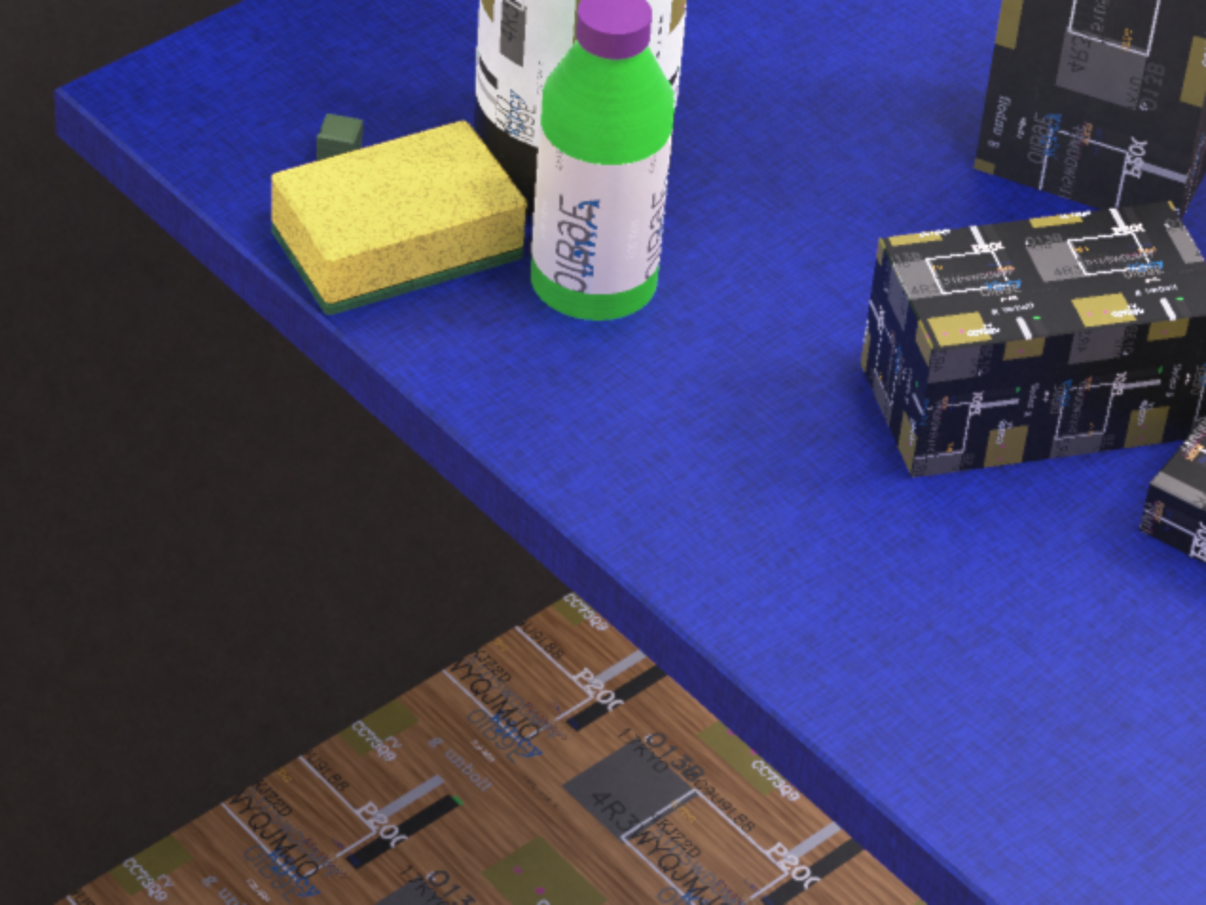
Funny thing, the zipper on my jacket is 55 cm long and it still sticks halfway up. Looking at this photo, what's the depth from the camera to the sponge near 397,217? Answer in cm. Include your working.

Actual size ≈ 6.6 cm
Edge pixels: (378, 145), (419, 288)
Apparent size = √((419 − 378)² + (288 − 145)²) = 149 px
Focal length ≈ 3610 px
Depth = focal length × actual size ÷ apparent size = 3610 × 6.6 ÷ 149 = 159.9 cm
